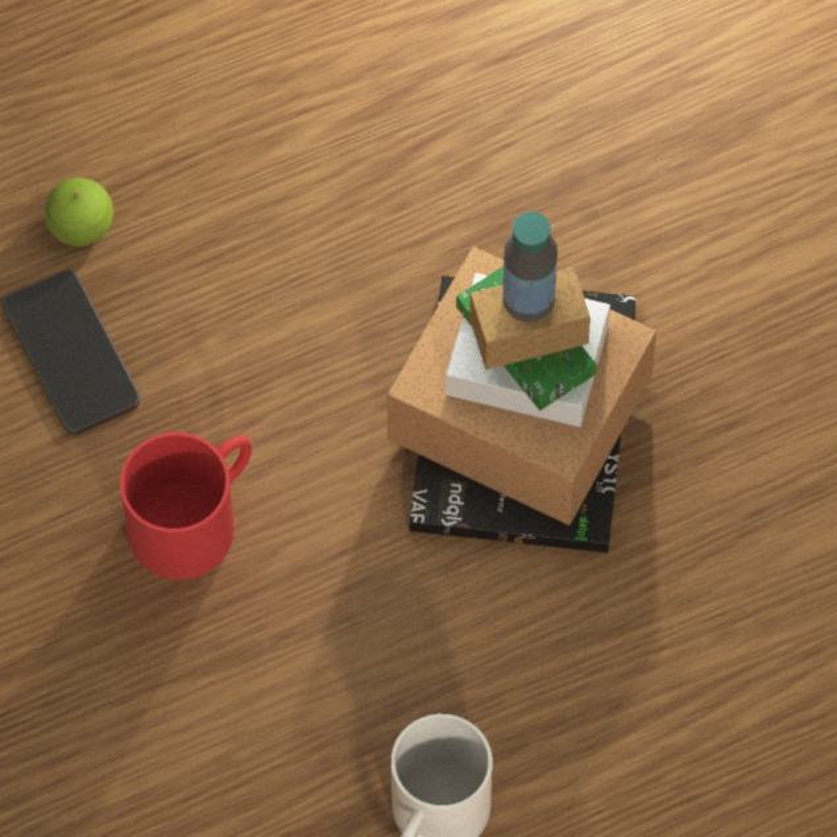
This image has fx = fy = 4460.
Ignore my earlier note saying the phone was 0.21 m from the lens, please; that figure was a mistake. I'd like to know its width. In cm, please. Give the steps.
Distance from the camera: about 385.9 cm
Edges: (34, 370), (107, 333)
Apparent size = sqrt((107 - 34)^2 + (370 - 333)^2) = 82 px
Real size = distance from the camera * apparent size / focal length = 385.9 * 82 / 4460 = 7.1 cm
